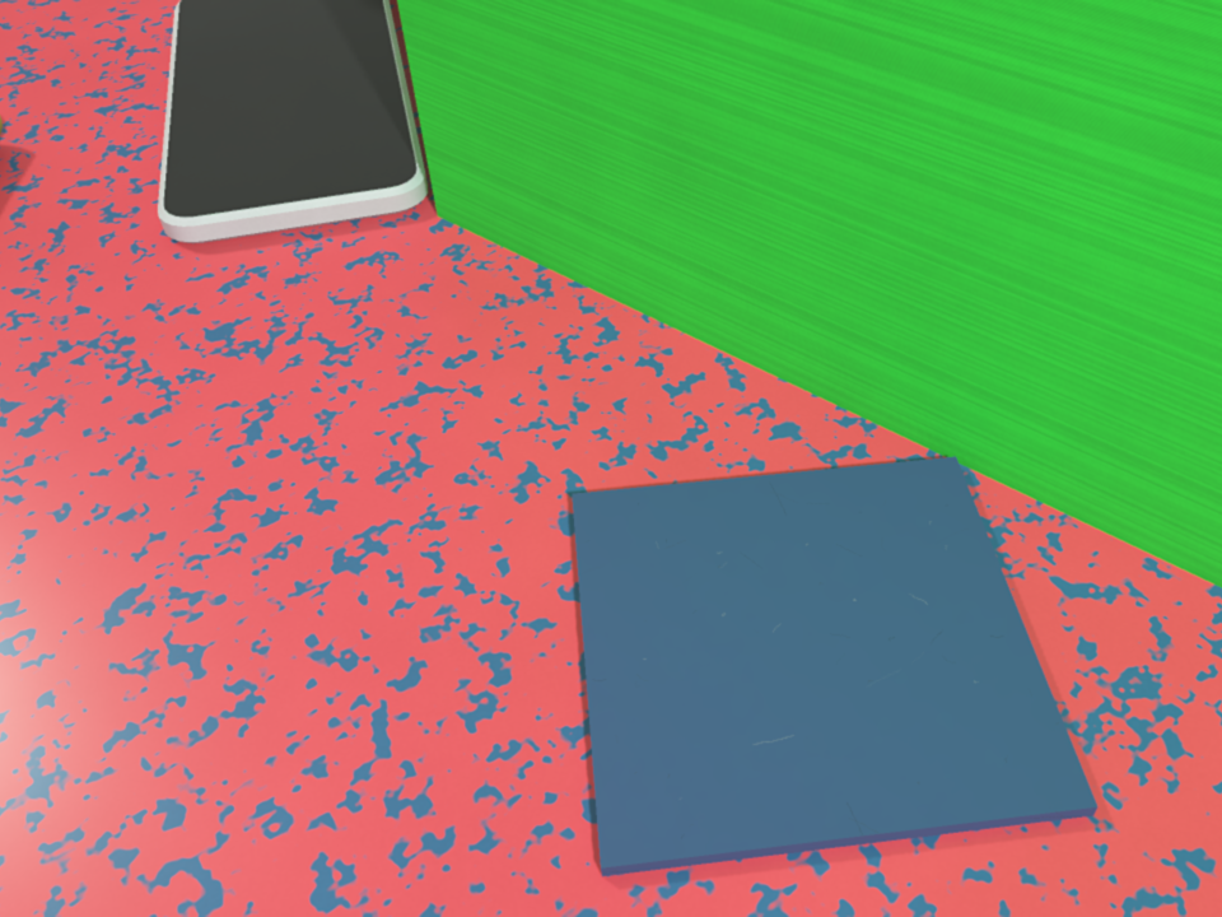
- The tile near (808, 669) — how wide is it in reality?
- Approximately 3.2 in.
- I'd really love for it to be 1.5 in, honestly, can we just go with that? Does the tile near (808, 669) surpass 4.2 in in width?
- No.
